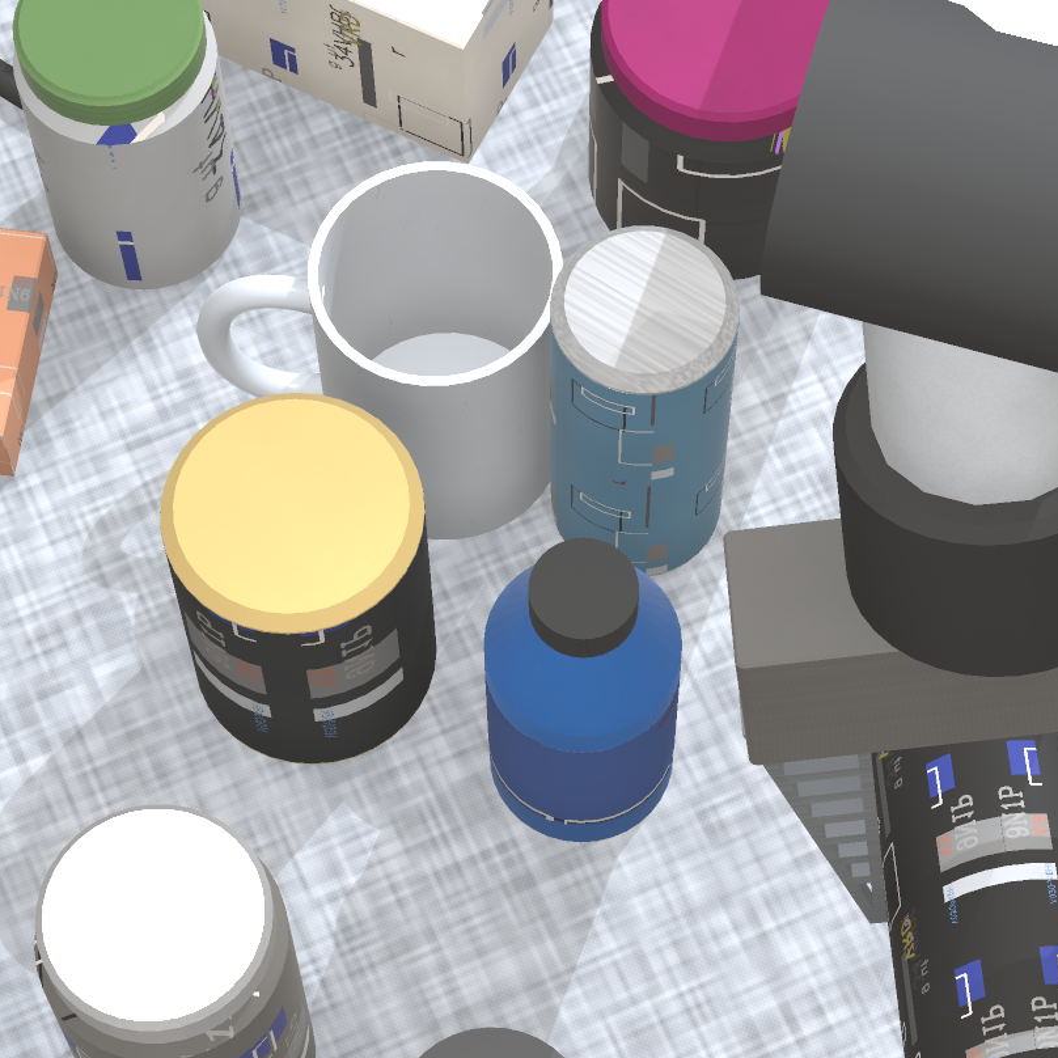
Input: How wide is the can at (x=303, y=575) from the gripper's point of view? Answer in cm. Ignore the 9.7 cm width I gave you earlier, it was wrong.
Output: 7.2 cm
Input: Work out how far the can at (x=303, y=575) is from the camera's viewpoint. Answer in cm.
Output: 96.7 cm
